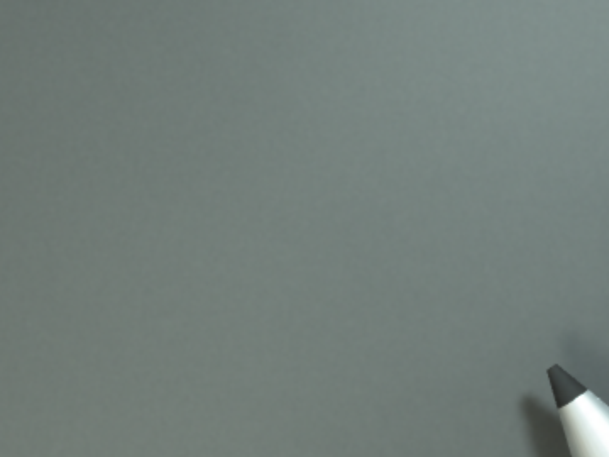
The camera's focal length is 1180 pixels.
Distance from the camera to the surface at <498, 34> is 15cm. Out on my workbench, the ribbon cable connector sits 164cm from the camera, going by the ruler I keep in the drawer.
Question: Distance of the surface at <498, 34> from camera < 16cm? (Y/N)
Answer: Y

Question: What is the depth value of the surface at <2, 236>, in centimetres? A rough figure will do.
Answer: 15cm from the camera.

